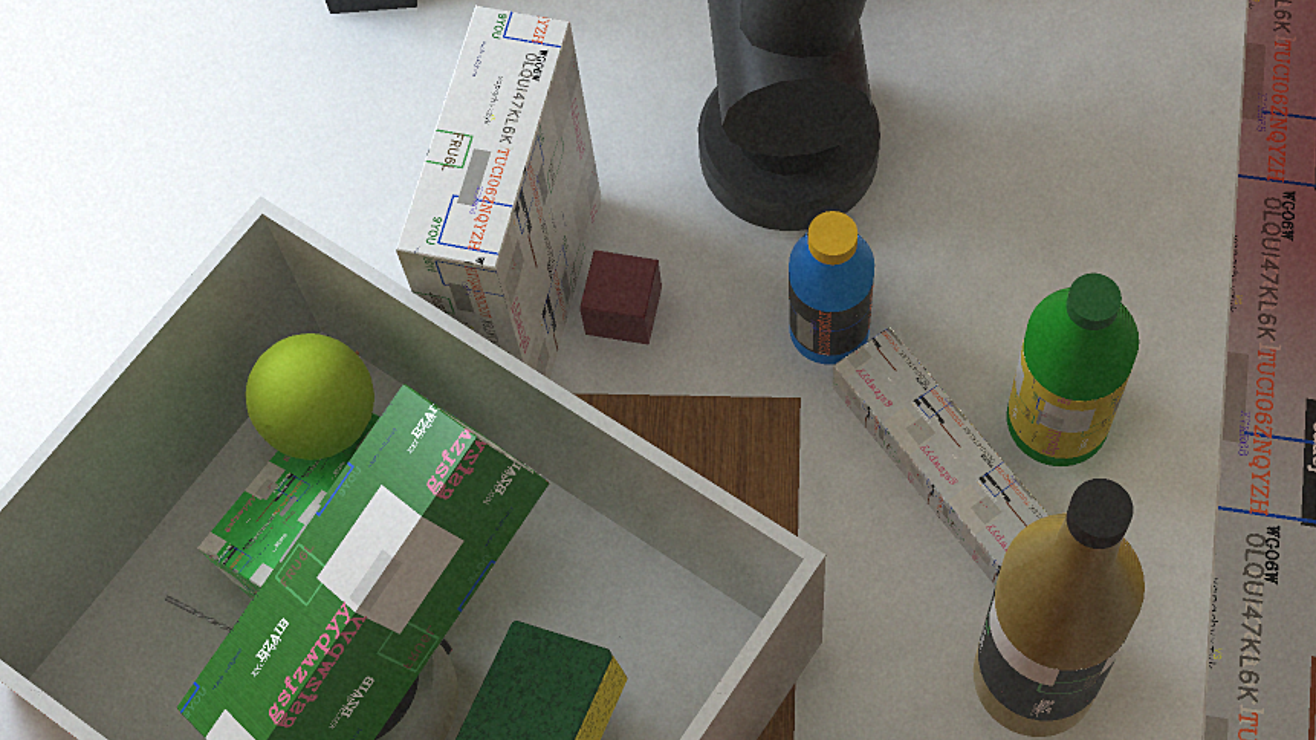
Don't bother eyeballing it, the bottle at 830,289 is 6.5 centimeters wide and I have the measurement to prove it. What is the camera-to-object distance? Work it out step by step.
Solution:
True span = 6.5 cm (as stated)
Edges: (789, 288), (871, 288)
Span in the image = 871 - 789 = 82 px
Focal length: about 2030 px
Depth = focal length * true span / span in the image = 2030 * 6.5 / 82 = 160.9 cm
